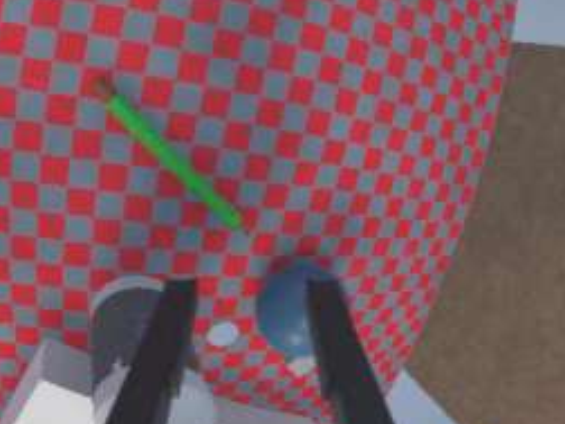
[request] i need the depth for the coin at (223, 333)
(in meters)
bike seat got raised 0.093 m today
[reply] 0.296 m.
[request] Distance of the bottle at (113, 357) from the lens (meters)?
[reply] 0.184 m.
